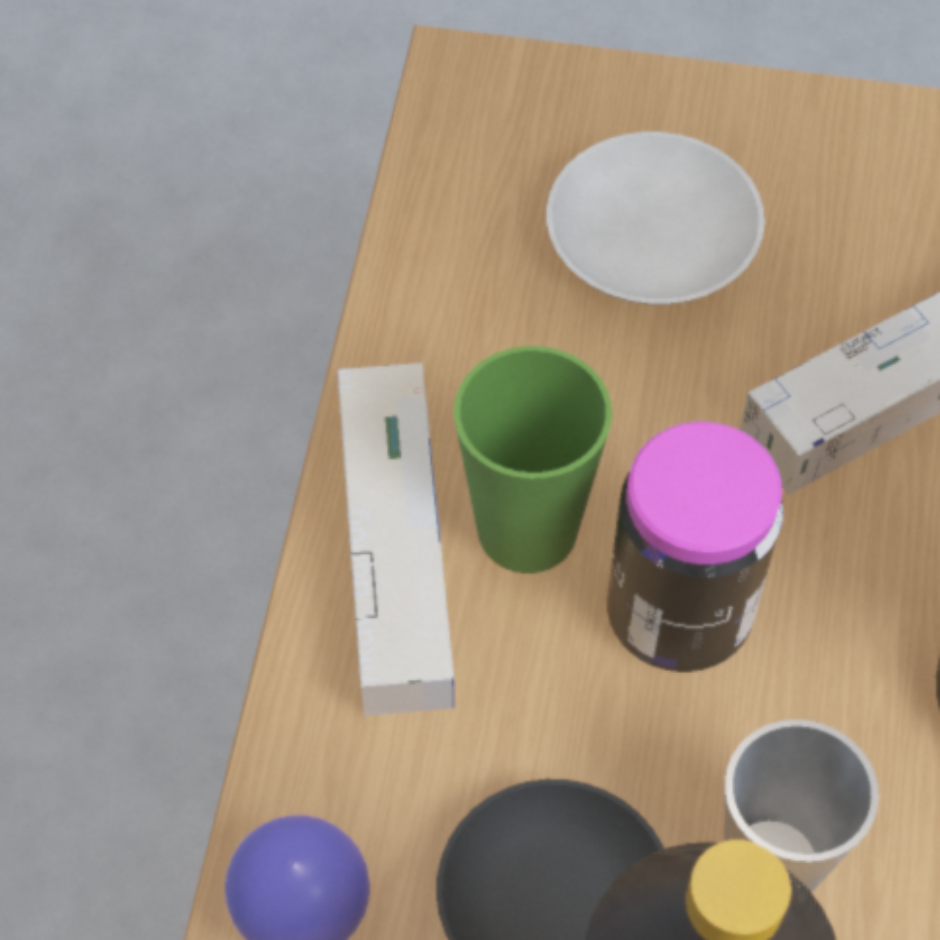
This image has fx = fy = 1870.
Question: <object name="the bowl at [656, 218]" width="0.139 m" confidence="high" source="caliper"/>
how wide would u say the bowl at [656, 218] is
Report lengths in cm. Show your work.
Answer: Physical size = 13.9 cm, as given
So the width is 13.9 cm.
